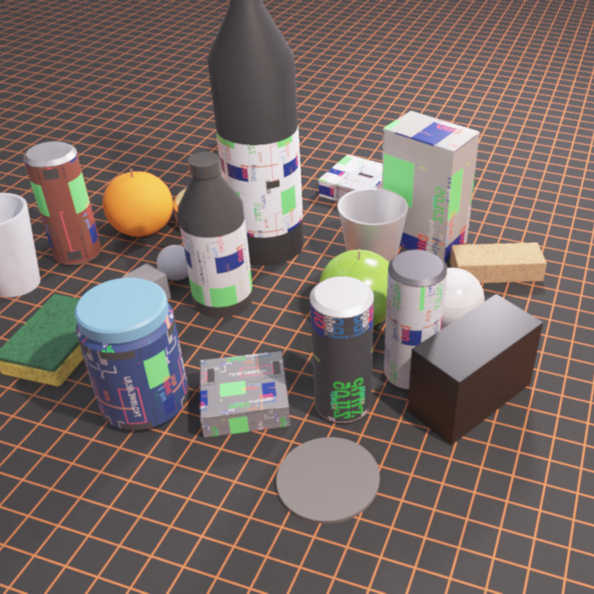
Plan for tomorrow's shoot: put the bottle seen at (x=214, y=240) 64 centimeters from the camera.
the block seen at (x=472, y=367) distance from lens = 63 centimeters
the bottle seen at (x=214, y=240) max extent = 18 centimeters
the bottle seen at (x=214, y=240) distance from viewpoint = 73 centimeters
